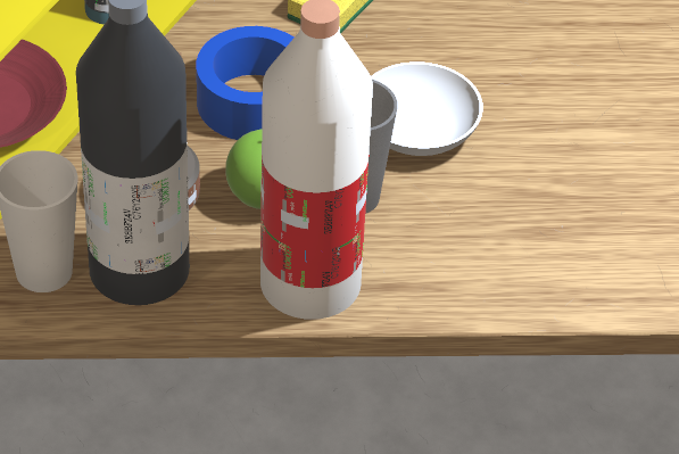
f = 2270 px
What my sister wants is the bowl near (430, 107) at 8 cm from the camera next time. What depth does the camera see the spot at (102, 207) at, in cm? 187 cm from the camera.
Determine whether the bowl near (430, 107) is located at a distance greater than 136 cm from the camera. Yes
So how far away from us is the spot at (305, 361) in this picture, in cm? I'd estimate 271 cm.
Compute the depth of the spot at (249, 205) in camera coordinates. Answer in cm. The depth is 201 cm.
